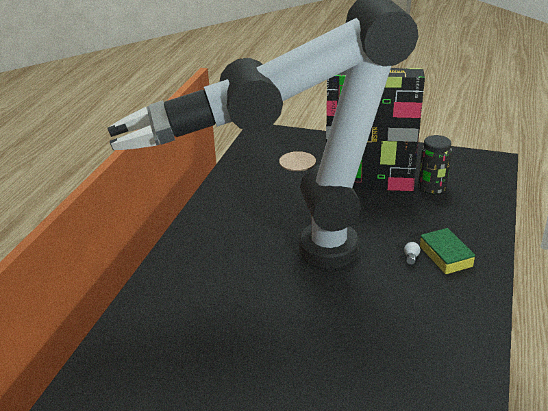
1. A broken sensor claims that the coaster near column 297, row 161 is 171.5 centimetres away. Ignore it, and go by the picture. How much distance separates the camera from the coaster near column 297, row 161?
163.7 centimetres.
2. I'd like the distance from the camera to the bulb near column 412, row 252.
129.5 centimetres.
